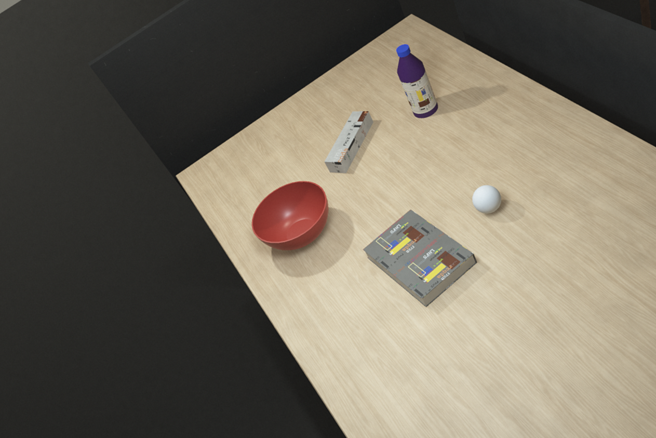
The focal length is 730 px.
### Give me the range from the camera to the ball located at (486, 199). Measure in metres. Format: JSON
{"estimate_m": 1.43}

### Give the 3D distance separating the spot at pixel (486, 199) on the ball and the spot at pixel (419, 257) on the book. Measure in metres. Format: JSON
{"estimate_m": 0.175}

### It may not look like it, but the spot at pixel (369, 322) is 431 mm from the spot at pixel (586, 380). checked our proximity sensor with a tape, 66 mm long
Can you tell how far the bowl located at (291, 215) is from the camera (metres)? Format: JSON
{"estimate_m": 1.739}

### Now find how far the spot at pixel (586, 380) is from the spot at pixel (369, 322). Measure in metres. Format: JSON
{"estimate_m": 0.431}

